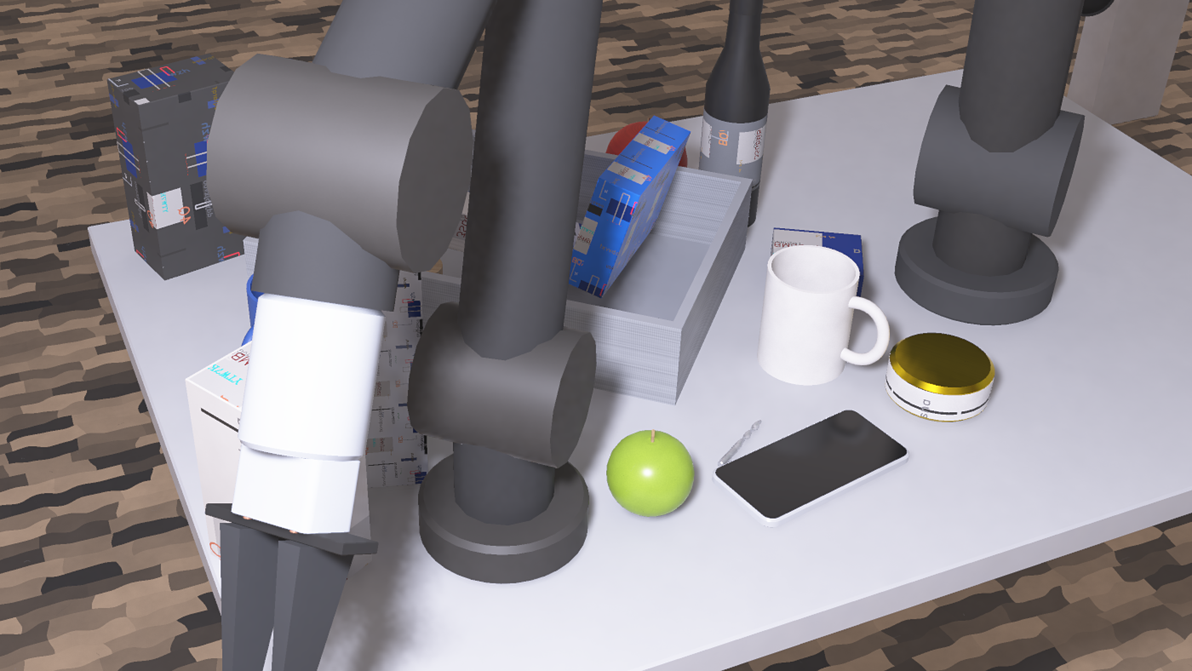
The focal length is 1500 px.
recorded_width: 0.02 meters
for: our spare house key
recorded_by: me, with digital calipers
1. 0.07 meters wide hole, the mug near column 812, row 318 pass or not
Nope
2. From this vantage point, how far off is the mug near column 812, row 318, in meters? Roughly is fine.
1.21 meters
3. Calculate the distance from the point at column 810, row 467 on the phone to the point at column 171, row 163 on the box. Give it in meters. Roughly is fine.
0.6 meters
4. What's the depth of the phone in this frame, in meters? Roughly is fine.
1.14 meters
